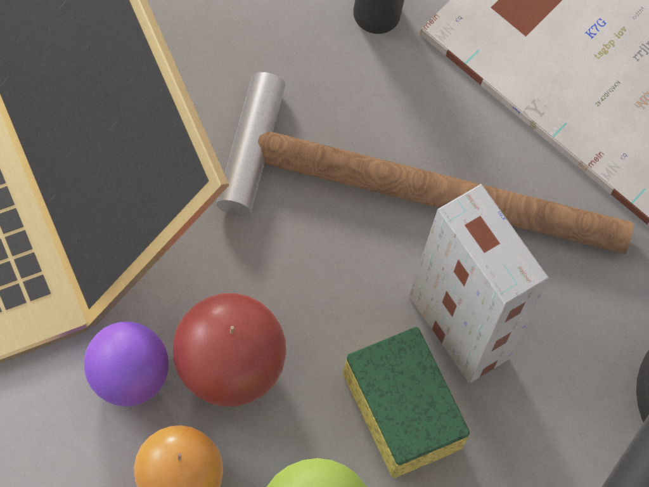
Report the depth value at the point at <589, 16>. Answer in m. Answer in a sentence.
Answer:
The distance from the camera to the point at <589, 16> is 1.73 m.
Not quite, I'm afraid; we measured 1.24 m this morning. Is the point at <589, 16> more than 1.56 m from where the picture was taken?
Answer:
Nope.
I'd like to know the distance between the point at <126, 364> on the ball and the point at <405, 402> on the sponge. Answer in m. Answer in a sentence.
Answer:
Going straight from the point at <126, 364> on the ball to the point at <405, 402> on the sponge covers 0.14 m.
